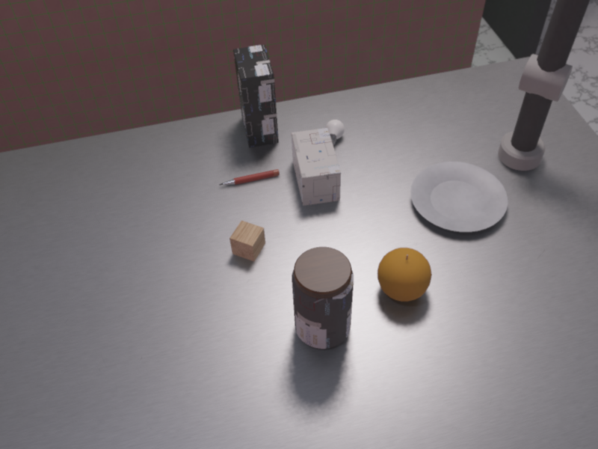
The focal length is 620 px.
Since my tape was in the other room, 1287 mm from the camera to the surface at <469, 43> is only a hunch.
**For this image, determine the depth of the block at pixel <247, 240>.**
1017 mm

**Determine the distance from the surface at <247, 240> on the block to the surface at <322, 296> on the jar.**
232 mm

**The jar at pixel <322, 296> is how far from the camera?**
827 mm

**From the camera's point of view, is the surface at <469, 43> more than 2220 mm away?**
No

